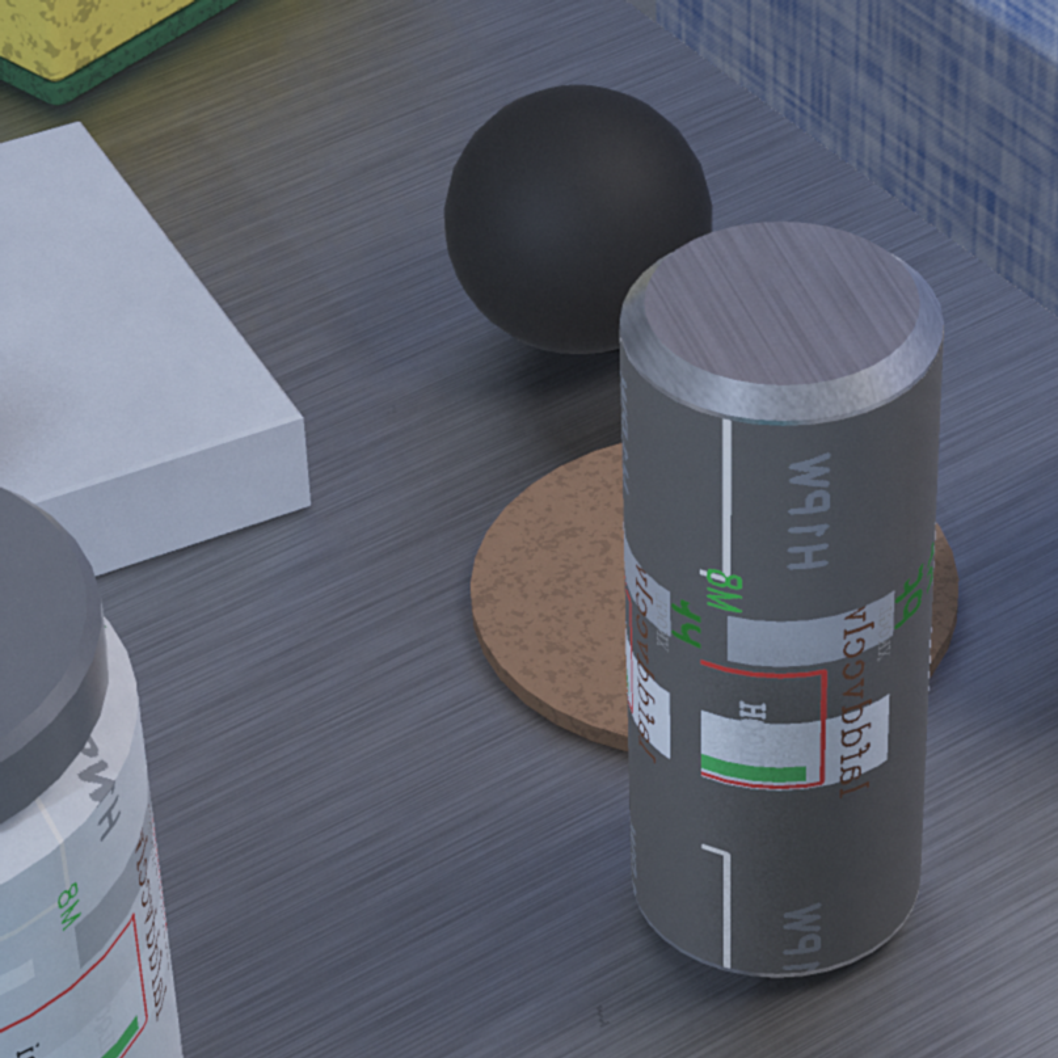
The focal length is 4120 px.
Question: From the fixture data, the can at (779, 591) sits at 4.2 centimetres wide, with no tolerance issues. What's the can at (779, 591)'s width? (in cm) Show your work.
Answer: Actual size ≈ 4.2 cm (as stated)
There's nothing to calculate: the width is 4.2 cm.
